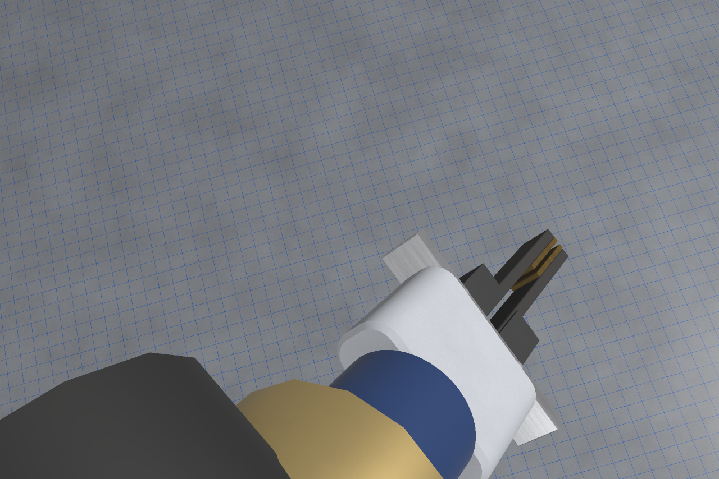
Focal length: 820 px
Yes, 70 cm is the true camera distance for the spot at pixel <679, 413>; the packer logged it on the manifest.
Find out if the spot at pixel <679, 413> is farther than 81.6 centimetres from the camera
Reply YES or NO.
NO.
